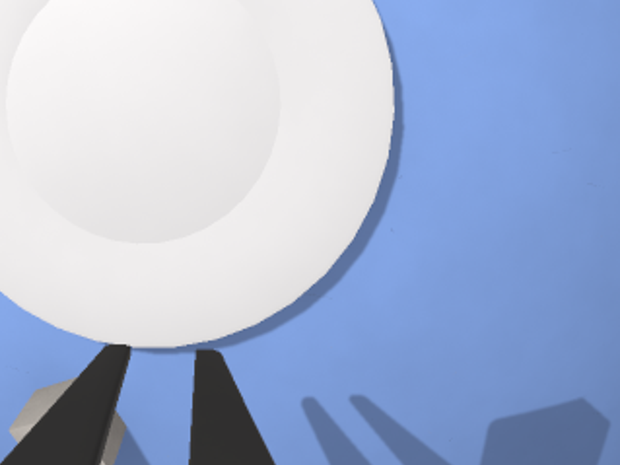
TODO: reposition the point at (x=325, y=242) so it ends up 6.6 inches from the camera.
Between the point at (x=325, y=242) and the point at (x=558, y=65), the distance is 6.5 inches.
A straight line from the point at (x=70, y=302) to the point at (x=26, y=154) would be 3.1 inches long.
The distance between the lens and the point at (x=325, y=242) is 9.1 inches.
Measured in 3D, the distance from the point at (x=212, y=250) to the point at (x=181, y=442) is 5.1 inches.
